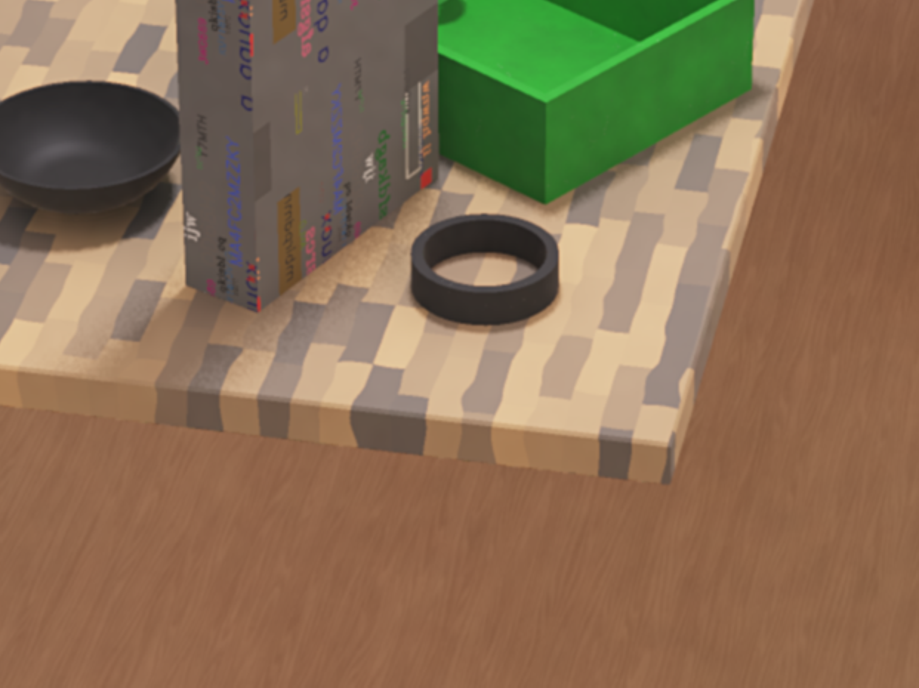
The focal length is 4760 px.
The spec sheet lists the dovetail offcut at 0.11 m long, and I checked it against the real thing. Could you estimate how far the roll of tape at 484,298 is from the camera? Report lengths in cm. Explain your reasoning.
True span ≈ 9.0 cm
Endpoints: (410, 269), (558, 269)
Span in pixels = 558 − 410 = 148 px
Distance from the camera = focal length × true span ÷ span in pixels = 4760 × 9.0 ÷ 148 = 289.5 cm
